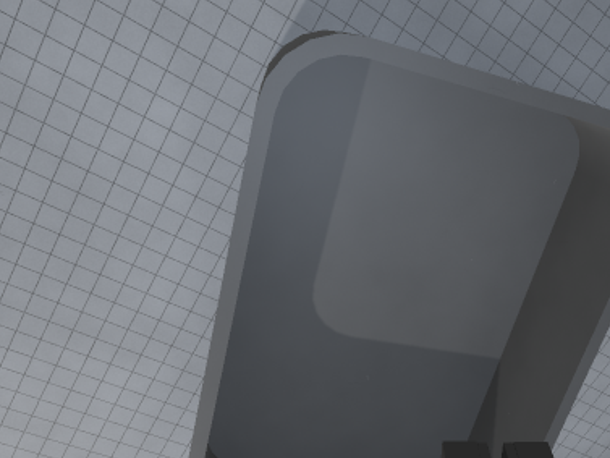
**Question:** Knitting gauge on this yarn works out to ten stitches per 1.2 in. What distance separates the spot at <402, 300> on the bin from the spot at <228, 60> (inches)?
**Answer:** 5.4

